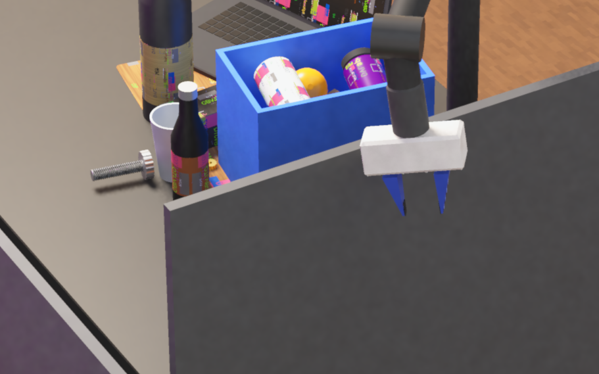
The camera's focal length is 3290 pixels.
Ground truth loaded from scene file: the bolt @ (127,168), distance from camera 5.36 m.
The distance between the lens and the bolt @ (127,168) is 5.36 m.
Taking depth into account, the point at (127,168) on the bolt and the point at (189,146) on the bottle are 0.18 m apart.
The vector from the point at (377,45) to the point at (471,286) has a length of 0.57 m.
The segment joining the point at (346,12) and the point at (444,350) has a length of 0.86 m.
